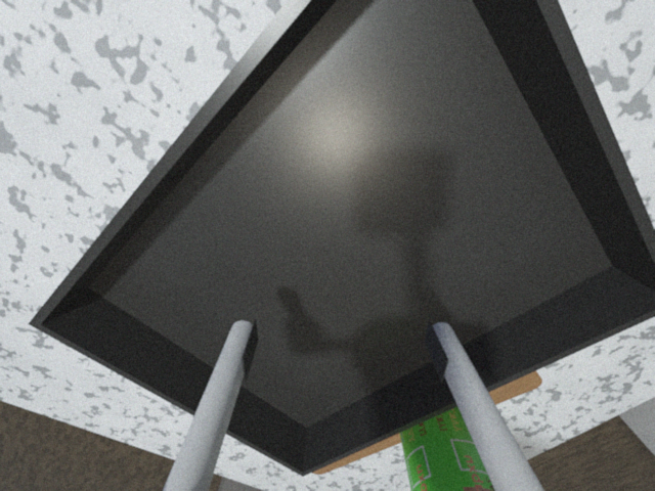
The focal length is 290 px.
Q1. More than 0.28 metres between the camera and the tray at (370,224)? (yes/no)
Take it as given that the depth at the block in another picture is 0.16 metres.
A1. no

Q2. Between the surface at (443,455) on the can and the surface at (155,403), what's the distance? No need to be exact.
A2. 0.28 metres

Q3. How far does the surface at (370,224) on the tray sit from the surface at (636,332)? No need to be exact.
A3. 0.25 metres

